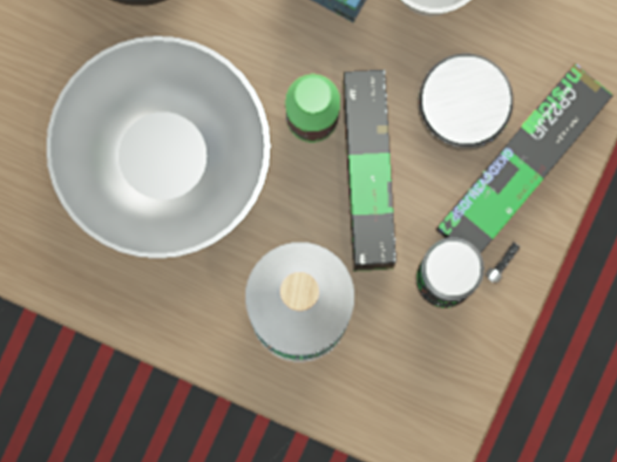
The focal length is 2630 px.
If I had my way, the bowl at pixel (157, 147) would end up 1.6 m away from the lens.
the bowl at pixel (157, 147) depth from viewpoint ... 2.4 m.
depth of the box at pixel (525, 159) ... 2.3 m.
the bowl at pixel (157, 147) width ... 0.2 m.
